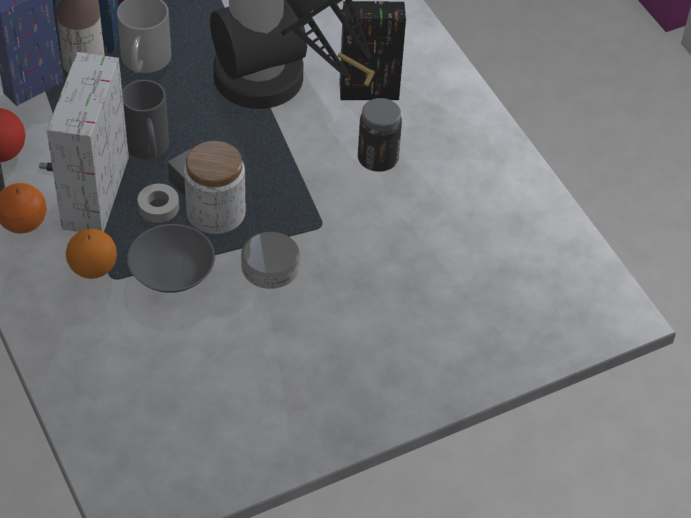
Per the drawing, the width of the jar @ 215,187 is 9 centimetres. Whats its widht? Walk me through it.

True size = 9.0 cm (your figure)
Answer: 9.0 cm
